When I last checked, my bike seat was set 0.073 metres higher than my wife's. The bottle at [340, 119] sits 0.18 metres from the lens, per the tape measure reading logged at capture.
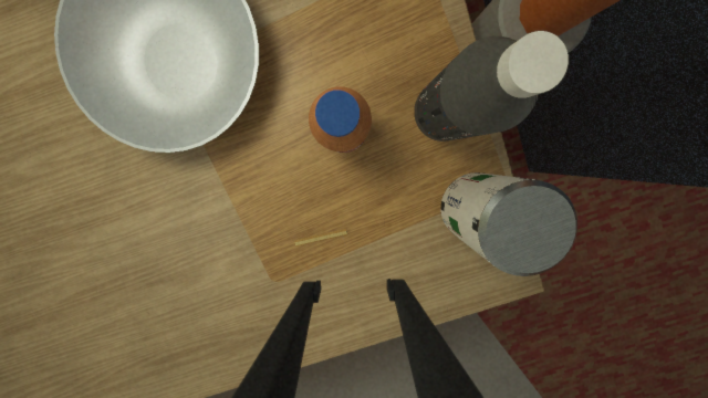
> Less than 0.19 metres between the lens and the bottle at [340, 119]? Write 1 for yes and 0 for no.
1
